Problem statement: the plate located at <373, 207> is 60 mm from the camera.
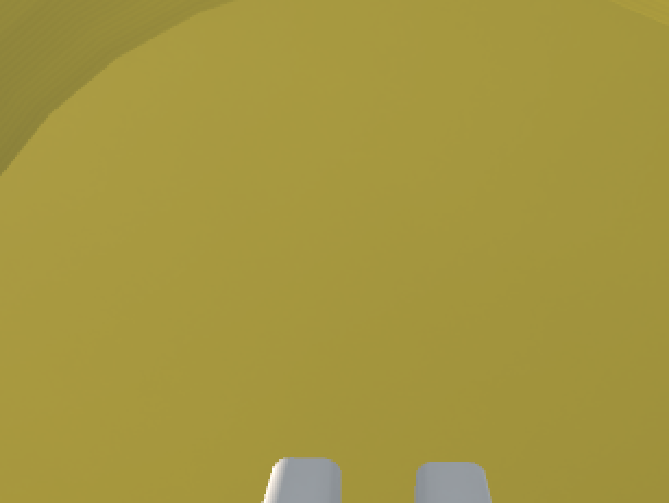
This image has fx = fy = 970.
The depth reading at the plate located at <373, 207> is 60 mm.
